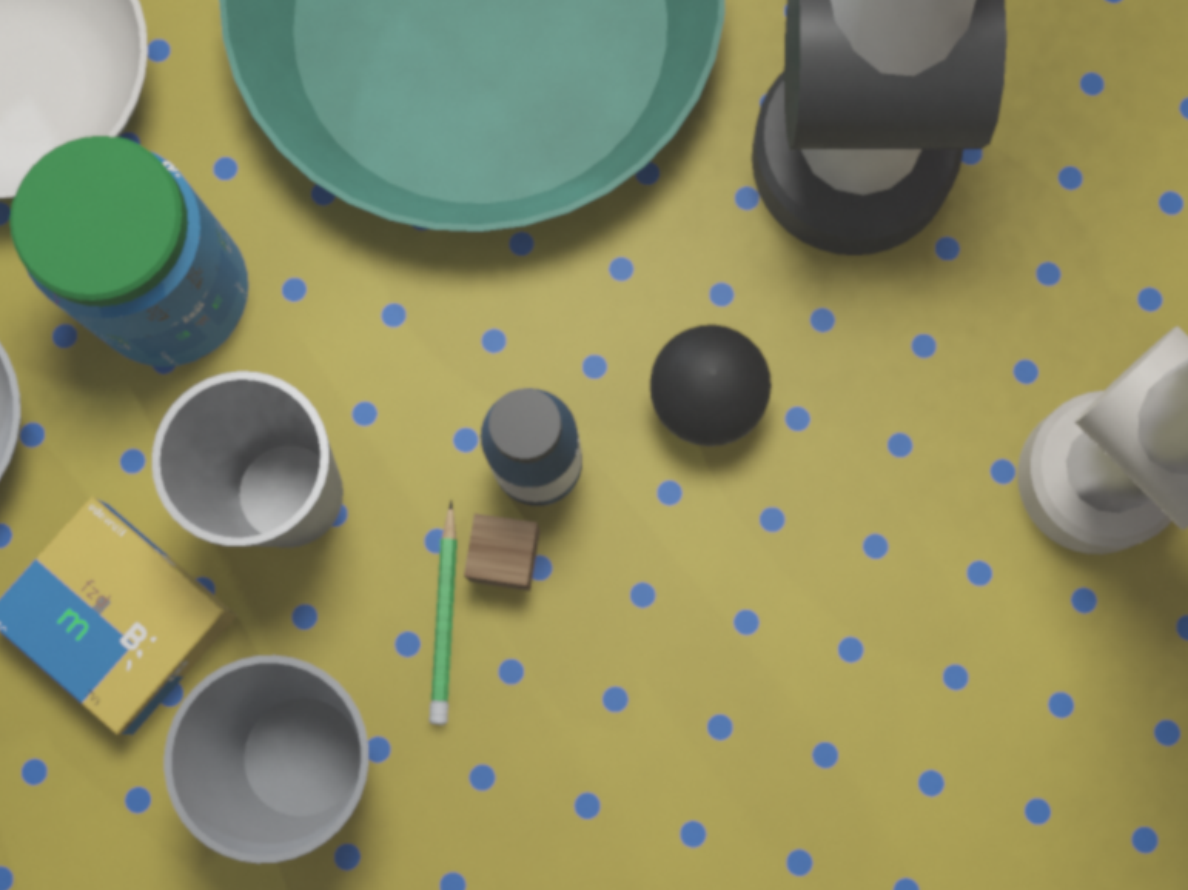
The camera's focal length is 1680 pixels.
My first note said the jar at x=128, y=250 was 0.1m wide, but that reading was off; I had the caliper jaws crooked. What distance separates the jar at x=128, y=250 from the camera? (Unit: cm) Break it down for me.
Real size ~ 7.4 cm
Opposite edges: (68, 313), (191, 190)
Apparent size = sqrt((191 - 68)**2 + (313 - 190)**2) = 174 px
Distance from the camera = focal length * real size / apparent size = 1680 * 7.4 / 174 = 71.4 cm
